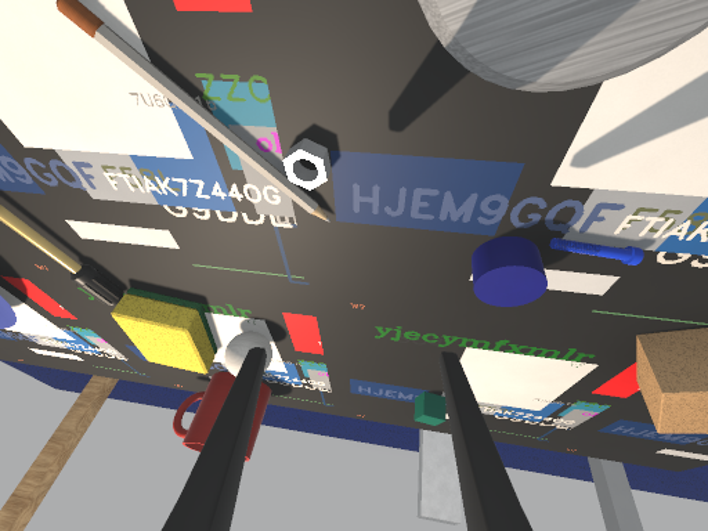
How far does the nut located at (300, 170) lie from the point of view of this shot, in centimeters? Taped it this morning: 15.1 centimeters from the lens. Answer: 15.1 centimetres
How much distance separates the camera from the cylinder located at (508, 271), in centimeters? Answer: 15.6 centimetres
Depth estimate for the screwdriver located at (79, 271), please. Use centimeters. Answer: 24.2 centimetres
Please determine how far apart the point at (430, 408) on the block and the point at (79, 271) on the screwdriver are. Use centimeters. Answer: 32.1 centimetres
